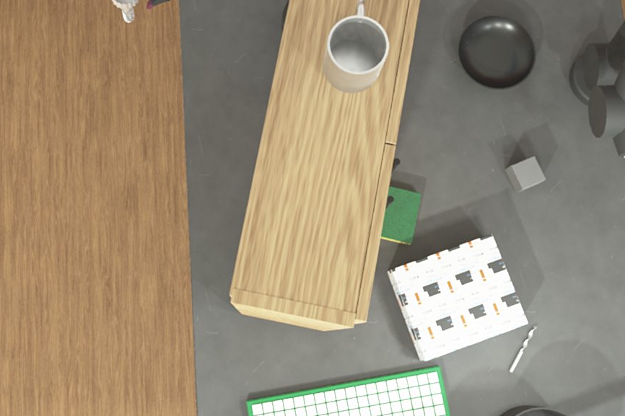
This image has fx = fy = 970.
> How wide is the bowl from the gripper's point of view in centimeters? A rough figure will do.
15 cm.
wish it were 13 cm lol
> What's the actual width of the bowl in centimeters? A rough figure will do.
15 cm.
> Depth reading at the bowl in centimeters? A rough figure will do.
193 cm.
